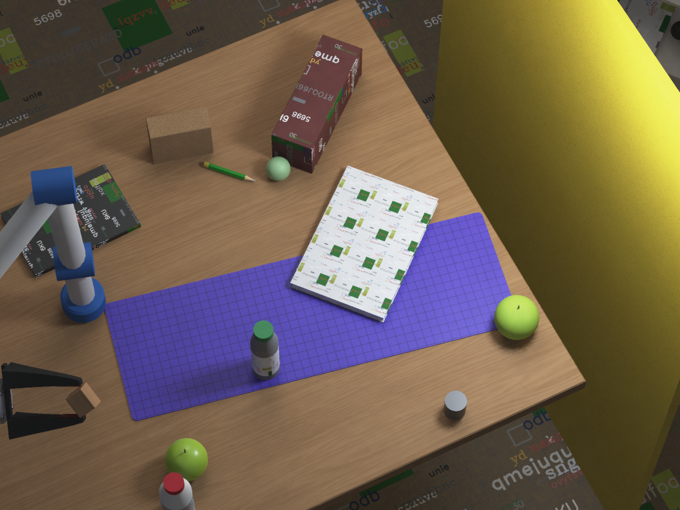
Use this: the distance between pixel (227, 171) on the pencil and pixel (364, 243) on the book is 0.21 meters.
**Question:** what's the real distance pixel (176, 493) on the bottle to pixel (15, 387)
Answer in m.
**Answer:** 0.23 meters

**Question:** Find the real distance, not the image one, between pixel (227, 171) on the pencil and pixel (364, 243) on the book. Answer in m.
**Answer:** 0.21 meters

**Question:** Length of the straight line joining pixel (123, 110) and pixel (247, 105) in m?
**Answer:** 0.16 meters

